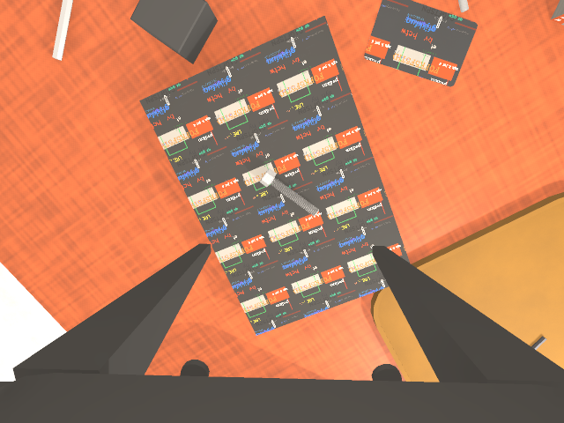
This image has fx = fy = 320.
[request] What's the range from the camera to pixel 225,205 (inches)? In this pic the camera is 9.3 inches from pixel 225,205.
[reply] 9.3 inches.
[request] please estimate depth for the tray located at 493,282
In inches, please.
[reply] 10.9 inches.
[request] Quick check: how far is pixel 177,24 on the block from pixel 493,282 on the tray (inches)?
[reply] 12.5 inches.
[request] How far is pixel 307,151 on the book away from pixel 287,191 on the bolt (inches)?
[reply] 1.3 inches.
